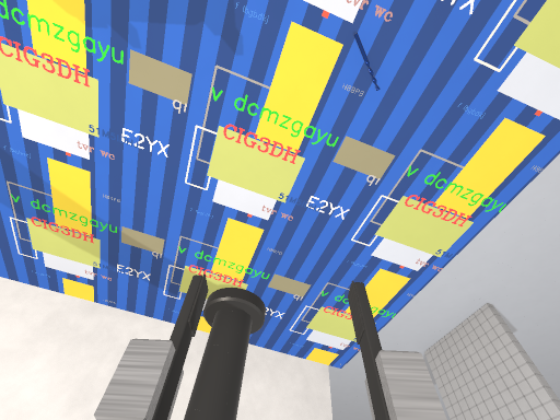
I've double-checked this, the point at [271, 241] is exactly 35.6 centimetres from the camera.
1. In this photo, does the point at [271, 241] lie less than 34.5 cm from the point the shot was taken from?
no
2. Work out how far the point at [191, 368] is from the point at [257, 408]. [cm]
13.8
